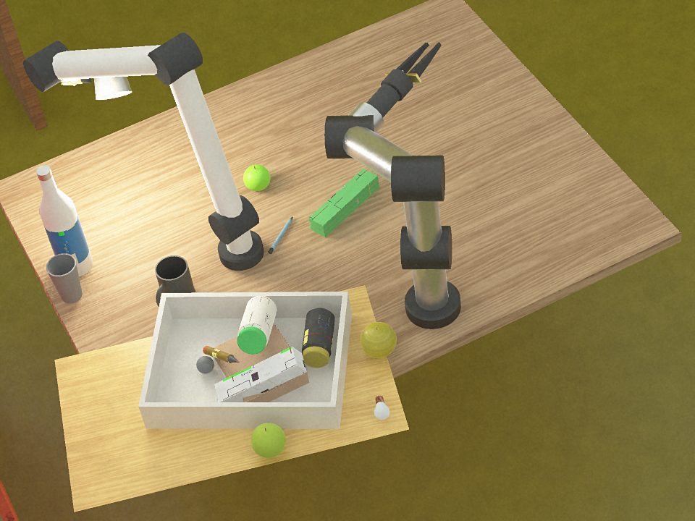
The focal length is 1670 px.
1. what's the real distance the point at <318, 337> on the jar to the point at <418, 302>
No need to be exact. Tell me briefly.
About 0.2 m apart.
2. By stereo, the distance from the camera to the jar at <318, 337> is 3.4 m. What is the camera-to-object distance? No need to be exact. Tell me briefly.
According to the information above, 3.4 m.
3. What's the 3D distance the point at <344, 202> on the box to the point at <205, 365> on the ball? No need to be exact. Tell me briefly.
Straight line: 0.5 m.
